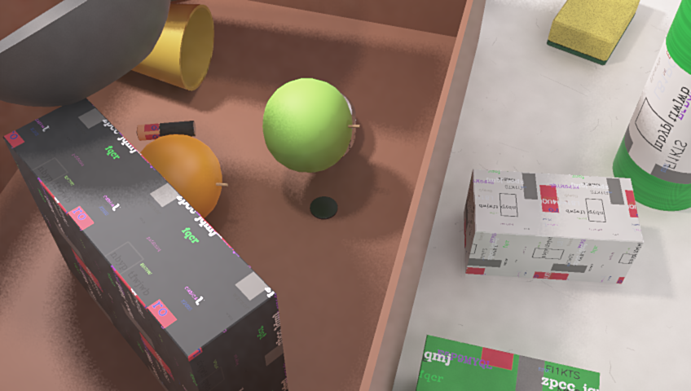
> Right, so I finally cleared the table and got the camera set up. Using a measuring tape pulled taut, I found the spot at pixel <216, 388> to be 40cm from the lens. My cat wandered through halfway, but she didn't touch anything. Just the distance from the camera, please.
40cm
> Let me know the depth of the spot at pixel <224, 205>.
about 59.4cm
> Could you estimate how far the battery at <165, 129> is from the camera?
about 57cm
